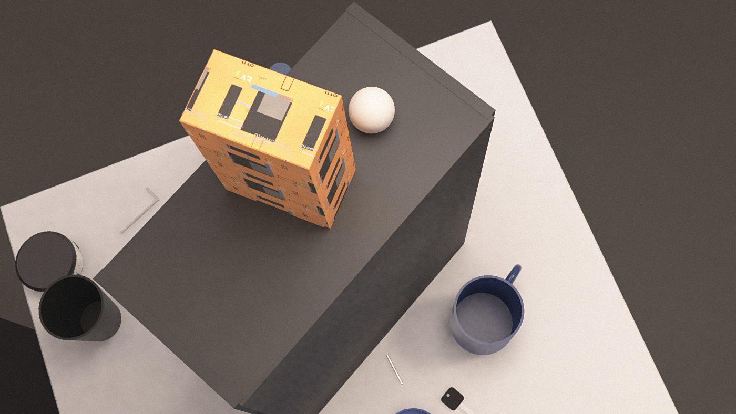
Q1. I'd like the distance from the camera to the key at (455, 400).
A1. It's about 47.3 inches away.

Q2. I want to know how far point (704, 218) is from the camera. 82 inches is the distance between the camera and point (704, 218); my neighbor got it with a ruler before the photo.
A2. You said it's 82 inches.

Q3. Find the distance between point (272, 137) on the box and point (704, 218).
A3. 66.4 inches

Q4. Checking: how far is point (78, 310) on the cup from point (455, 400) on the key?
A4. I get 20.6 inches.

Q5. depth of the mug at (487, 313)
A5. The depth is 48.3 inches.

